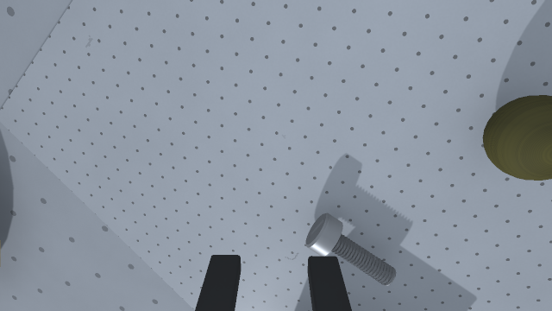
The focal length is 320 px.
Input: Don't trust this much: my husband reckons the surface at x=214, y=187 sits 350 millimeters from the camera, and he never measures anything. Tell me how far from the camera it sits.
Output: Maybe 168 millimeters.
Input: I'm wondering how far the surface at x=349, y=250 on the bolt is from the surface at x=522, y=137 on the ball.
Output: 82 millimeters or so.
